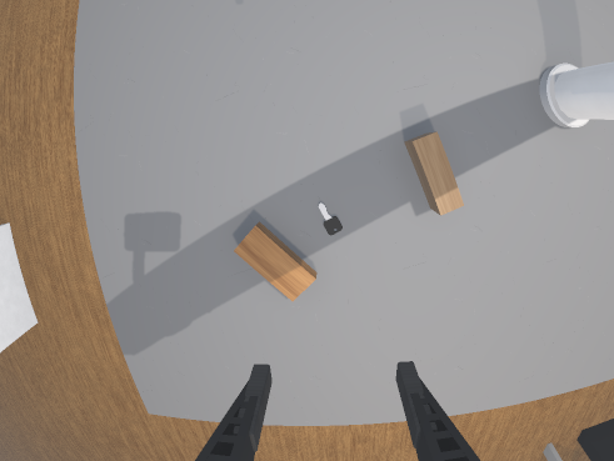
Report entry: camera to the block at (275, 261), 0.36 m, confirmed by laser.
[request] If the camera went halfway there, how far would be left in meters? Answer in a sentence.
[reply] That comes to 0.18 m.
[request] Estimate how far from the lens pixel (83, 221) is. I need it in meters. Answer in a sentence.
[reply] The camera sees pixel (83, 221) at a depth of 1.071 m.
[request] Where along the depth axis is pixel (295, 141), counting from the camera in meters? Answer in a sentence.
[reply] The camera sees pixel (295, 141) at a depth of 0.346 m.
